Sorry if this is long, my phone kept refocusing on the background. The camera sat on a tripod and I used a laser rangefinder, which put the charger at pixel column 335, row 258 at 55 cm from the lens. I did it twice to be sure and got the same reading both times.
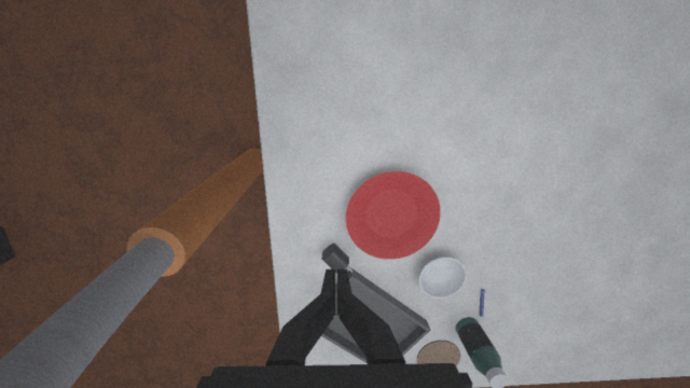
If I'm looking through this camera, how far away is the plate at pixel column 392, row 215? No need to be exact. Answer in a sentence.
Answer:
Relative to the camera, the plate at pixel column 392, row 215 sits at a depth of 56 cm.
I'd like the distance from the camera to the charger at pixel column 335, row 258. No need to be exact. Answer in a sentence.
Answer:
The camera sees the charger at pixel column 335, row 258 at a depth of 55 cm.
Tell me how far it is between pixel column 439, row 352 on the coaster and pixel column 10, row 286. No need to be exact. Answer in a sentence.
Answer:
Pixel column 439, row 352 on the coaster and pixel column 10, row 286 are 194 cm apart.
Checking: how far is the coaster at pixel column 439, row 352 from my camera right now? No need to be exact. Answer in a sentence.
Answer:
The camera depth at the coaster at pixel column 439, row 352 is 68 cm.
